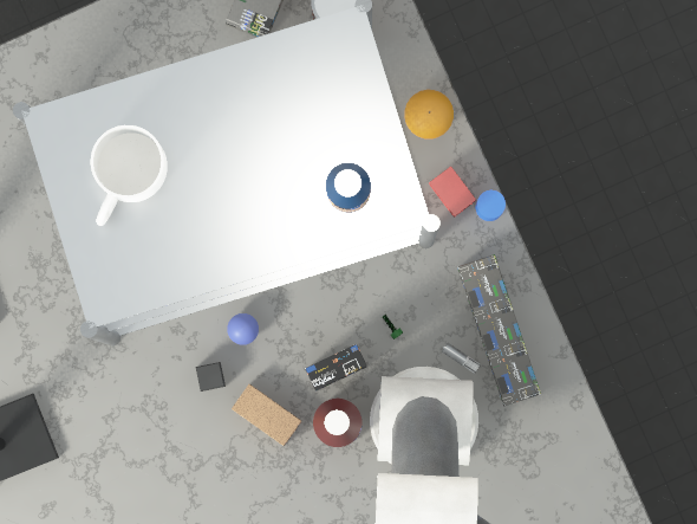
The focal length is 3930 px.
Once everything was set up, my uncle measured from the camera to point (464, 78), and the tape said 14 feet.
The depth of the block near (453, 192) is 12.1 feet.
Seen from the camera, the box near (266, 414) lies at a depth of 12.1 feet.
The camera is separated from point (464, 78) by 14 feet.
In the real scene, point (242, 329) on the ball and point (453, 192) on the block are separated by 0.8 feet, point to point.
